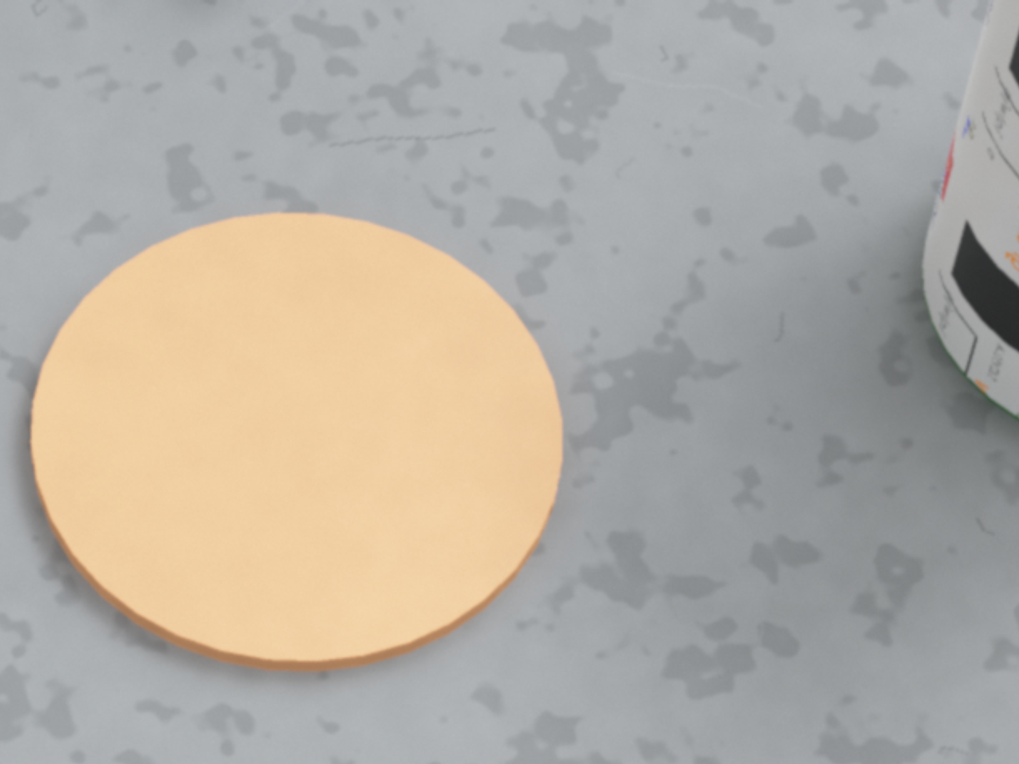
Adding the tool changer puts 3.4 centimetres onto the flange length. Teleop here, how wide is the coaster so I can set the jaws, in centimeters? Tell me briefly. Looks like 9.8 centimetres.
